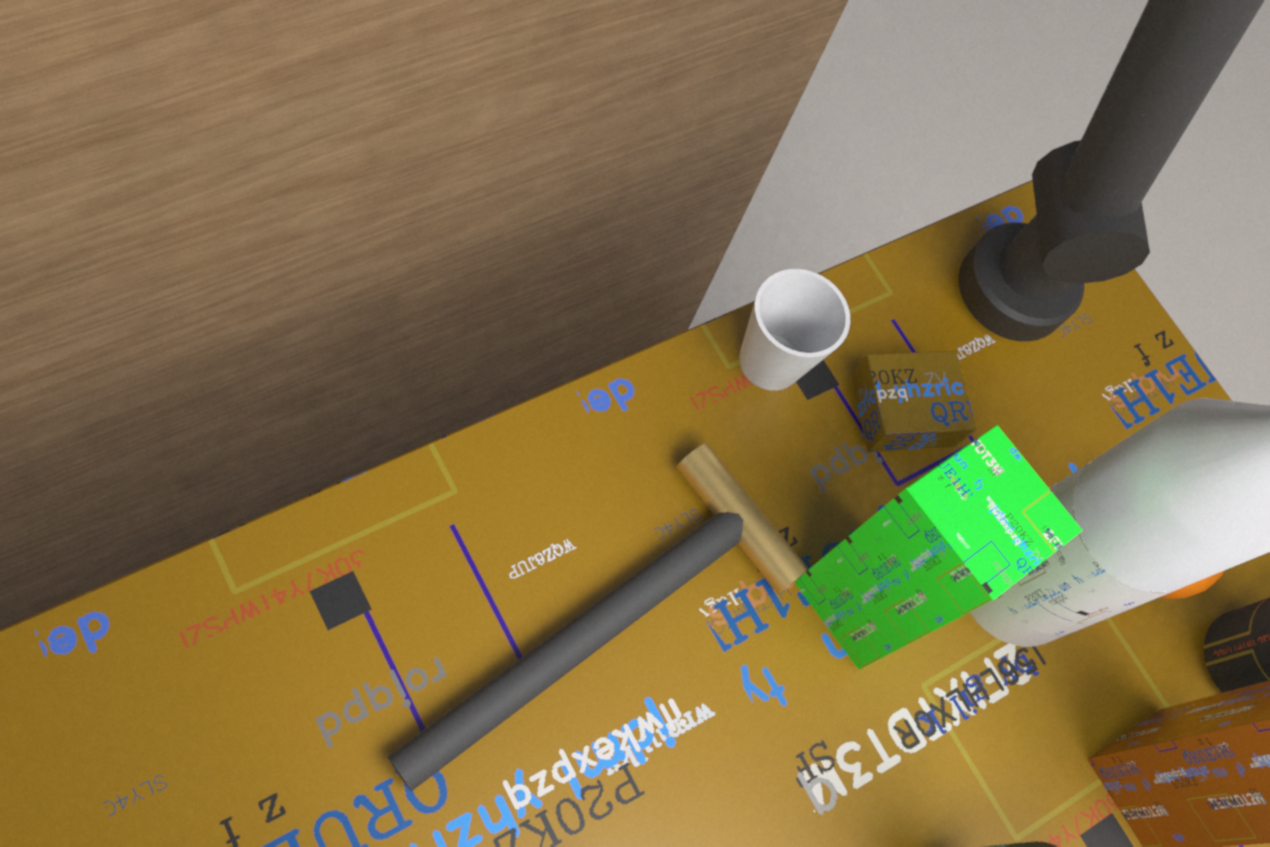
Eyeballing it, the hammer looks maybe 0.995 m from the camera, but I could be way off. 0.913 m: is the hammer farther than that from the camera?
No.

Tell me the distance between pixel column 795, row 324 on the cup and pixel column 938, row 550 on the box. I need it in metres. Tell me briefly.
Somewhere around 0.269 m.

